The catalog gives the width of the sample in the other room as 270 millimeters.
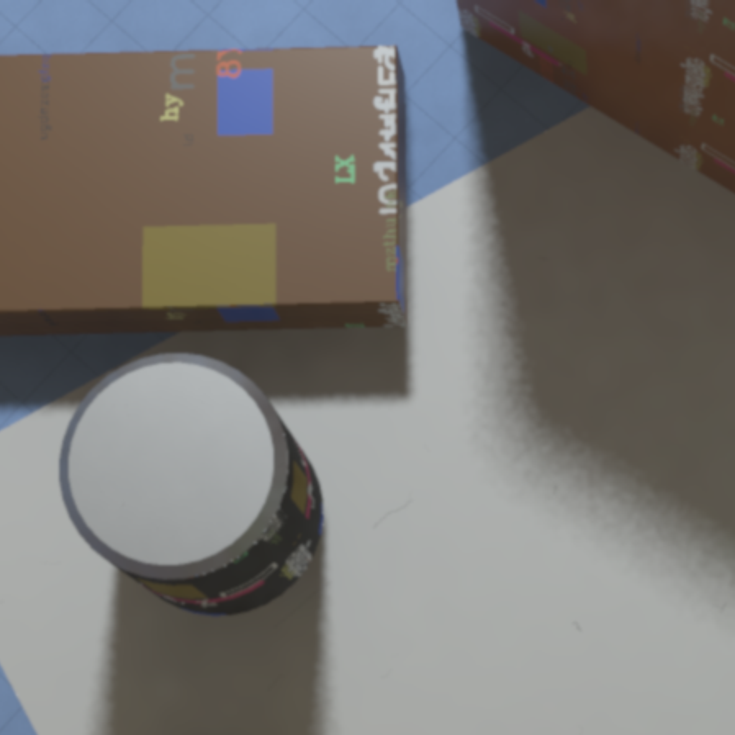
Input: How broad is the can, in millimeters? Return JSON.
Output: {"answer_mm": 72}
